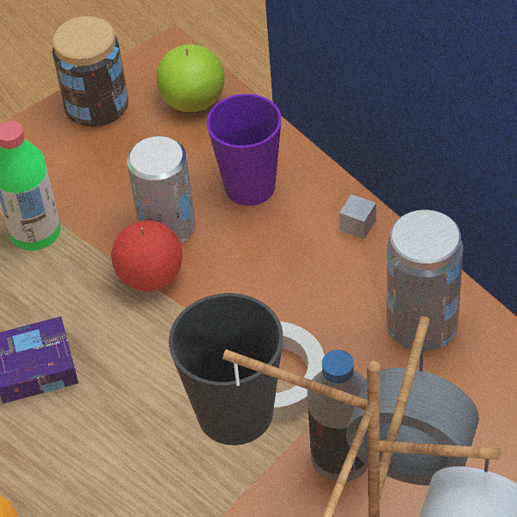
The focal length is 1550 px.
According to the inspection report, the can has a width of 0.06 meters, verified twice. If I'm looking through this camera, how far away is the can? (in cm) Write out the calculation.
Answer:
Real size = 6.0 cm (from the question)
Edge pixels: (133, 194), (190, 187)
Apparent size = √((190 - 133)² + (194 - 187)²) = 57 px
Distance from the camera = focal length × real size / apparent size = 1550 × 6.0 / 57 = 163.2 cm
